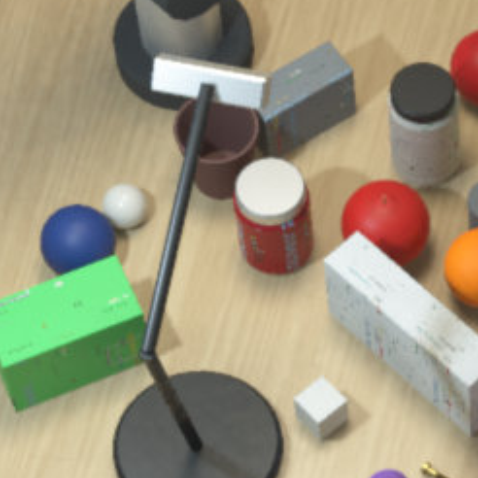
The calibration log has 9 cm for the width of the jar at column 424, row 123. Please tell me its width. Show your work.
True span ~ 9.0 cm (given)
There's nothing to calculate: the width is 9.0 cm.
